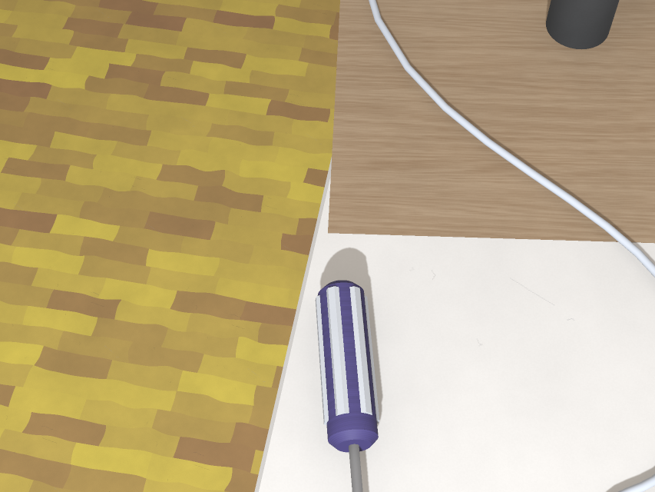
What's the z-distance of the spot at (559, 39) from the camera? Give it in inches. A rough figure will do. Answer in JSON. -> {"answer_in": 20}
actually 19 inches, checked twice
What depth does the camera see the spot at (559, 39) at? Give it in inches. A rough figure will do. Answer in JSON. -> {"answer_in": 19}
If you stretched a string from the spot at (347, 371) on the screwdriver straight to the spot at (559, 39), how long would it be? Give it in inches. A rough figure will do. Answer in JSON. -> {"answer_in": 8}
